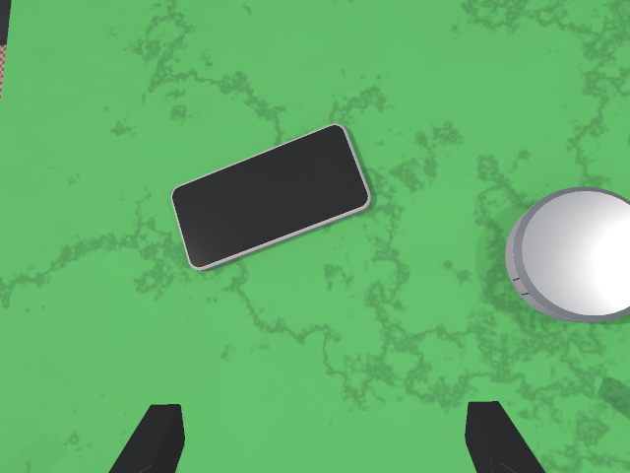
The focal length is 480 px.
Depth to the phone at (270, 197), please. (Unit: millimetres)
366

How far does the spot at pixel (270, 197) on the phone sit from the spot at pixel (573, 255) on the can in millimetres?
210

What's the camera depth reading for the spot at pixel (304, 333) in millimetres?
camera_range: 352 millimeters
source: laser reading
352

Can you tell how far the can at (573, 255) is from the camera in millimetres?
295

